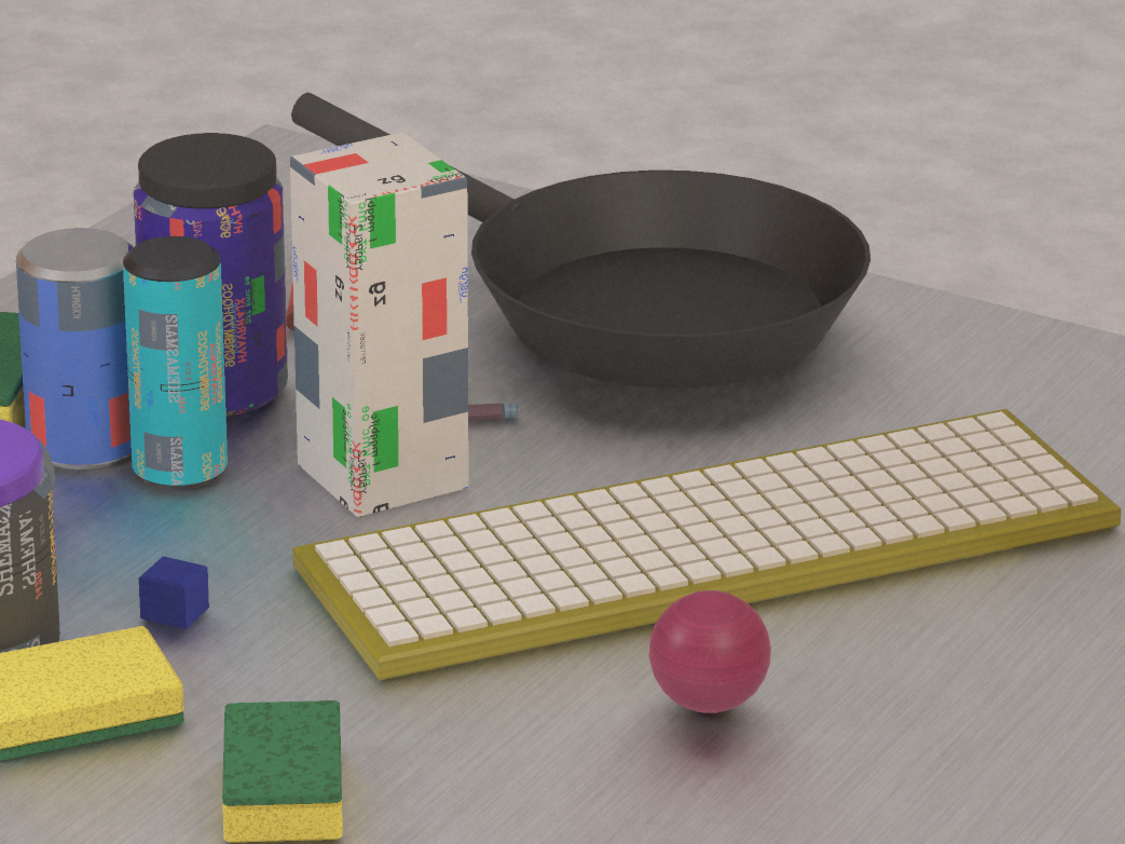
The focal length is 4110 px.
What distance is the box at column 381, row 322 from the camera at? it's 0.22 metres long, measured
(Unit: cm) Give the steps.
True span ≈ 22.0 cm (your figure)
Endpoints: (377, 138), (386, 509)
Span in the image = √((386 − 377)² + (509 − 138)²) = 371 px
Depth = focal length × true span ÷ span in the image = 4110 × 22.0 ÷ 371 = 243.7 cm
